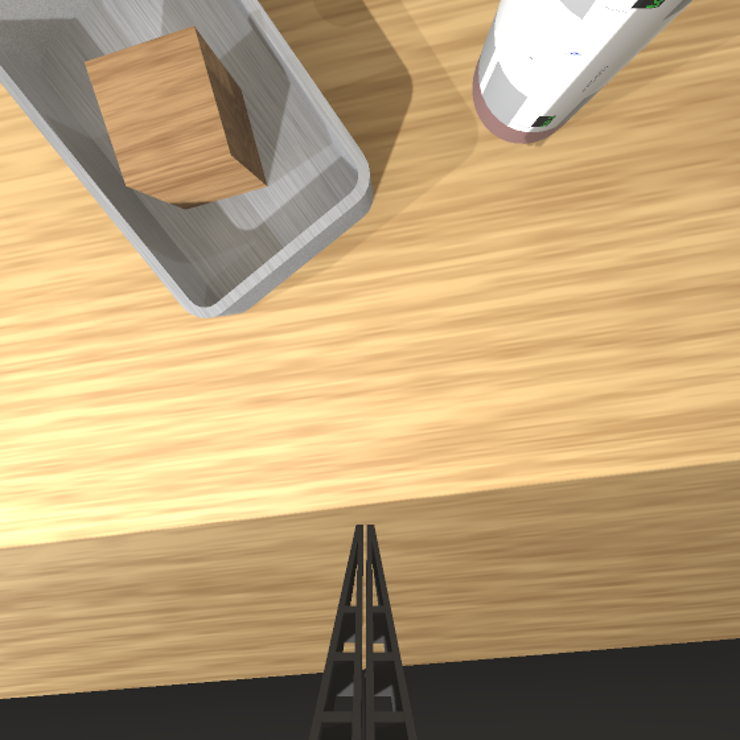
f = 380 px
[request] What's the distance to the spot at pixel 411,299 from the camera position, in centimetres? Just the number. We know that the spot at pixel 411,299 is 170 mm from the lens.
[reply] 17
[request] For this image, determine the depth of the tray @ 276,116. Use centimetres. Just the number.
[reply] 15.6
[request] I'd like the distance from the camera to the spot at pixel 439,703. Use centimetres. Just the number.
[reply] 20.4
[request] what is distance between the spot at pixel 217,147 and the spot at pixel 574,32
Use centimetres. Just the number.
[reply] 10.5
